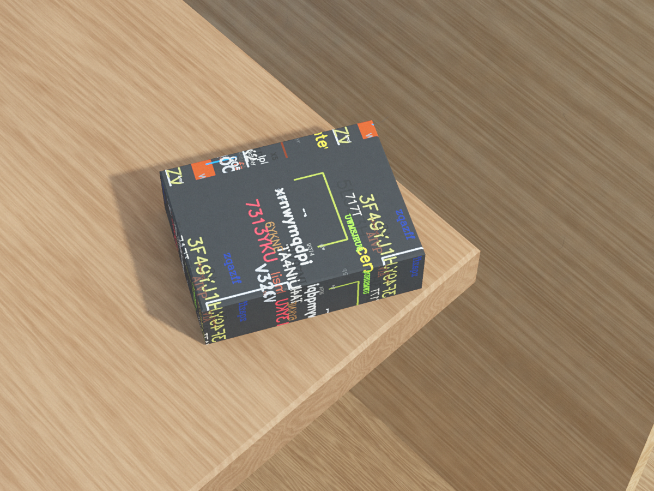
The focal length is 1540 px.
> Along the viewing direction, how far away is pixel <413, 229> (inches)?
25 inches.
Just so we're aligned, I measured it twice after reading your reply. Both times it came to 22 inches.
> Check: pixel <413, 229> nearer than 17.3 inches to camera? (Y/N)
N.
